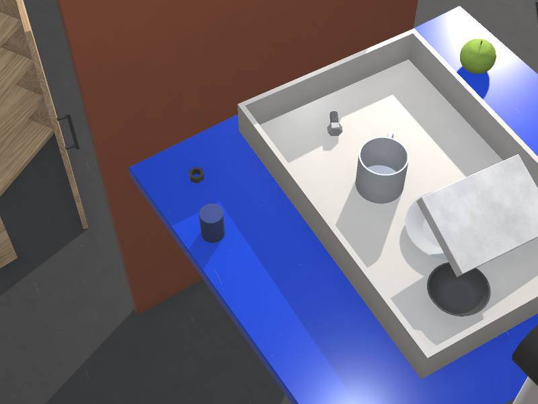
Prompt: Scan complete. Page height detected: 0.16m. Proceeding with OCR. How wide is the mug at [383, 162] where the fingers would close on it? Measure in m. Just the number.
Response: 0.08

